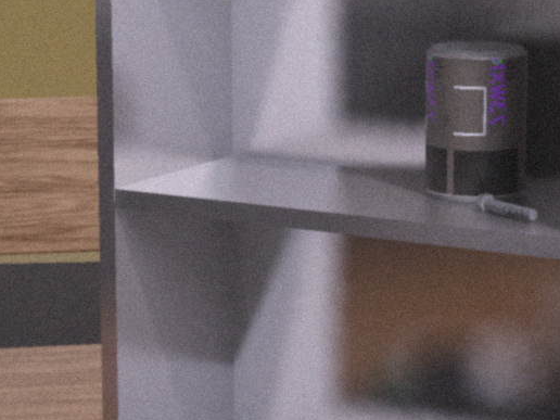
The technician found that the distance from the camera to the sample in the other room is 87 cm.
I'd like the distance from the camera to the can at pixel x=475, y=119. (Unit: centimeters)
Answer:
156 cm
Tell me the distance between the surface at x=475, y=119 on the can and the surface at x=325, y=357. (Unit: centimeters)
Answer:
29 cm
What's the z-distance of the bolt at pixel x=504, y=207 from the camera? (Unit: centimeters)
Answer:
151 cm
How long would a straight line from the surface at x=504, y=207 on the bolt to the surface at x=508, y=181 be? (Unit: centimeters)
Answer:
6 cm
